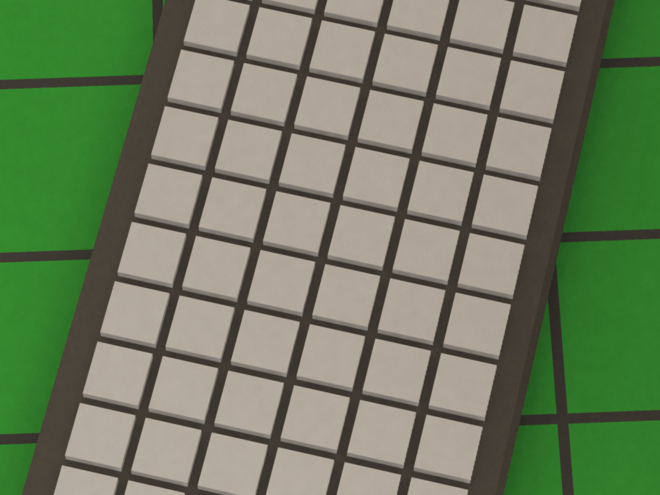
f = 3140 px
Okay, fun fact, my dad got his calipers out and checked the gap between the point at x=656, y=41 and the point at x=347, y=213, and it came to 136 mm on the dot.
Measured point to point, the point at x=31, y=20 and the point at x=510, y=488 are 244 mm apart.
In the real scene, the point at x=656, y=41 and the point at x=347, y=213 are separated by 136 mm, point to point.
